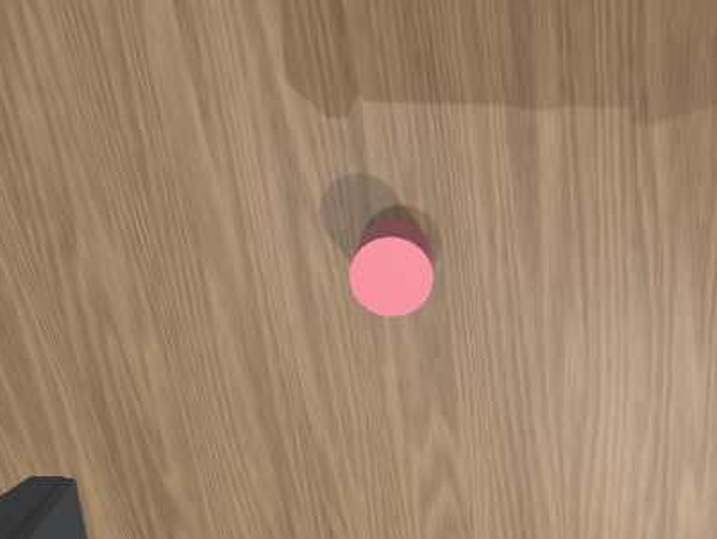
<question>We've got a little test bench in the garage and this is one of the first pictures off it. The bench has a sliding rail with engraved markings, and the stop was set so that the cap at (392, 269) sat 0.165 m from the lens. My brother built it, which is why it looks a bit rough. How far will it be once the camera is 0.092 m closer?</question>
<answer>It works out to 0.073 m.</answer>
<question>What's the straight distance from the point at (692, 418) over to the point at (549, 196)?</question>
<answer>It comes to 0.08 m.</answer>
